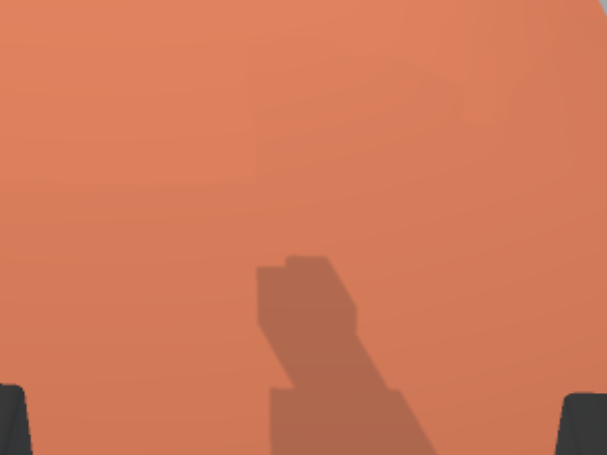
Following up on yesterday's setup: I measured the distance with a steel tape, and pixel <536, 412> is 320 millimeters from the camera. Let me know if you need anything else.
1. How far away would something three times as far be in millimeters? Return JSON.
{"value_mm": 960}
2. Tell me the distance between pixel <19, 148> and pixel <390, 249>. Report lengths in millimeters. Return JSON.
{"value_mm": 87}
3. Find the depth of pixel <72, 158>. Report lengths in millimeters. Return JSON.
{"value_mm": 272}
